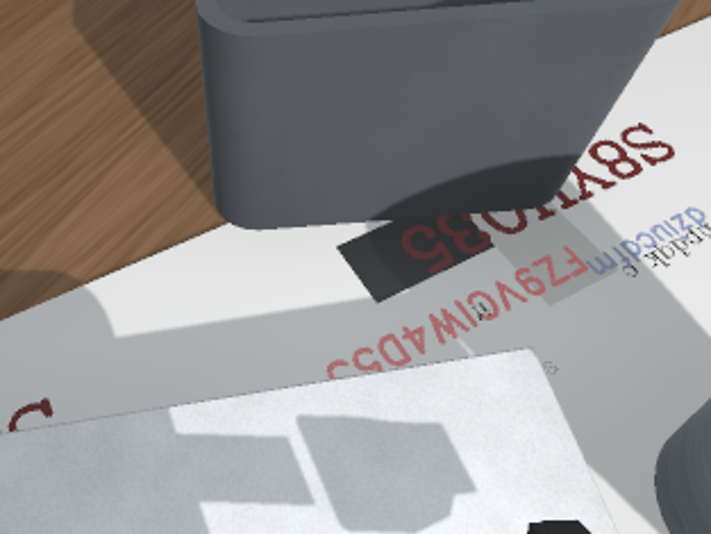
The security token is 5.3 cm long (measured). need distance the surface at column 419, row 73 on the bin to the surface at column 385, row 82 ~0.9 cm
